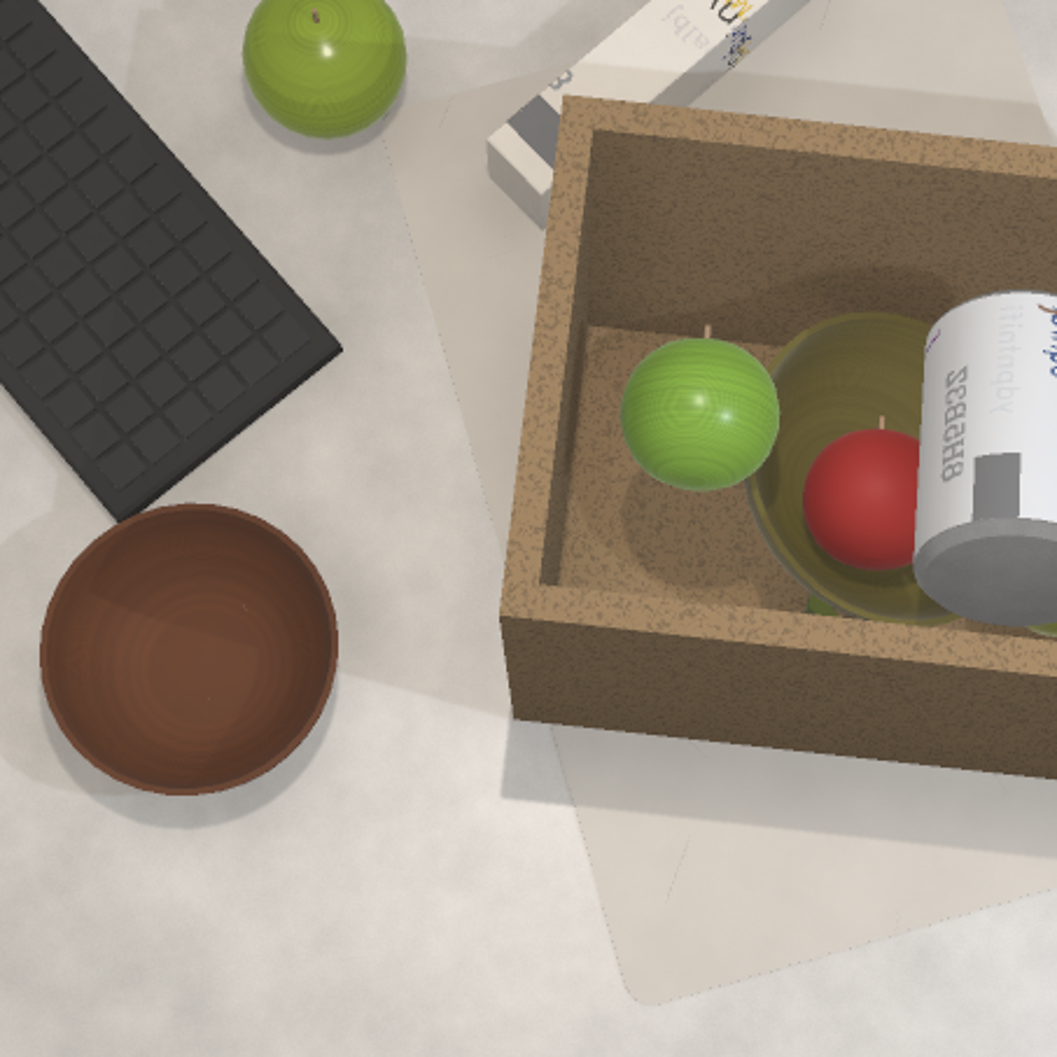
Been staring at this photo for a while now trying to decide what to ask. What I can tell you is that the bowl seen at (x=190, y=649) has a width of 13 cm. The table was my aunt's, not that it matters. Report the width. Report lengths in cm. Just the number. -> 13
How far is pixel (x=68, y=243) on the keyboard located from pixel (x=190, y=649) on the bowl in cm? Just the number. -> 20.5
